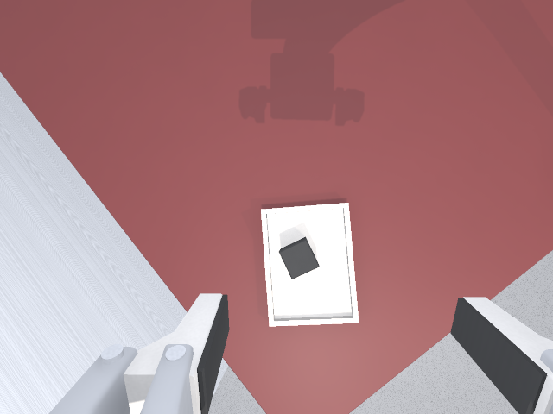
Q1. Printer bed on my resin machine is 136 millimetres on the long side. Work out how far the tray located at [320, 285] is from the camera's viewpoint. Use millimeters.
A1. 336 millimetres

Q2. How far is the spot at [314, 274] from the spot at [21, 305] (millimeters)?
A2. 605 millimetres

